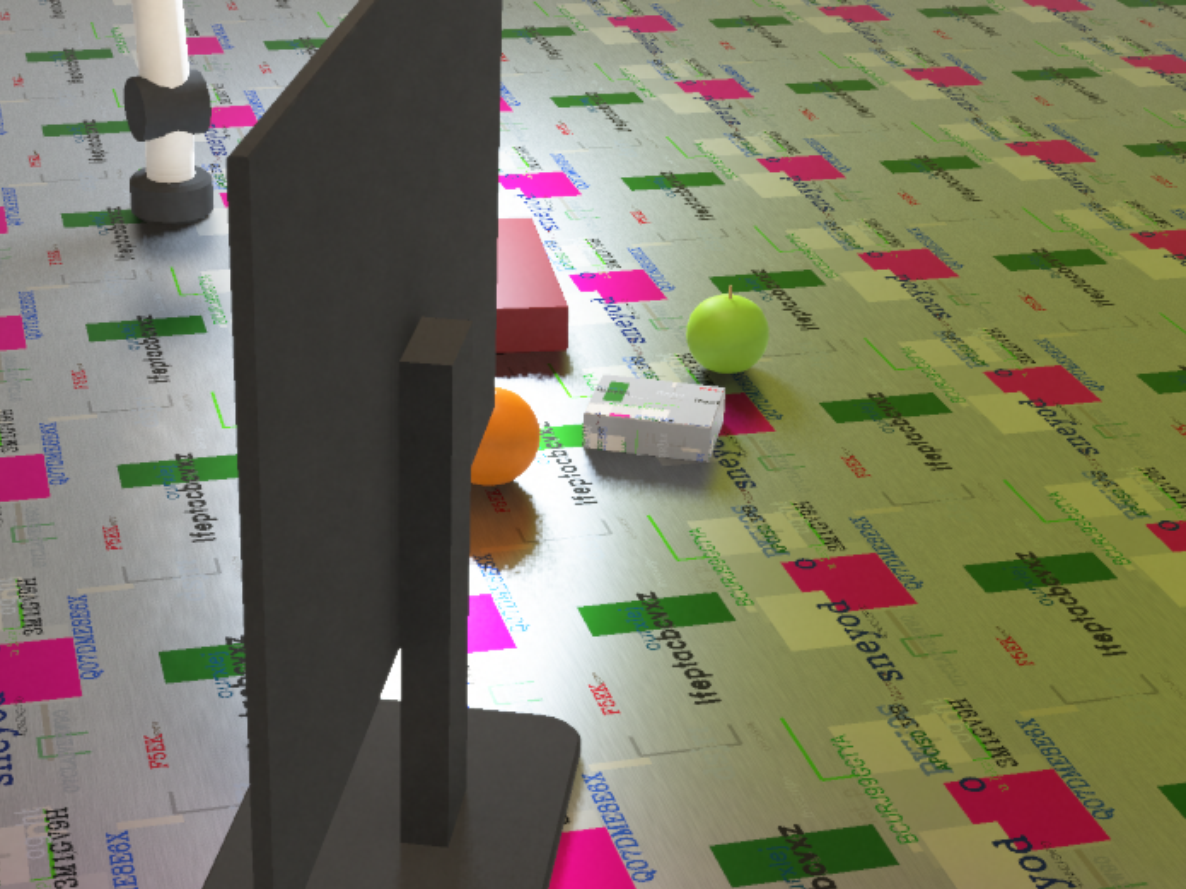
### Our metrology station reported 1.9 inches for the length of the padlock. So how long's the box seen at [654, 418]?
roughly 3.7 inches

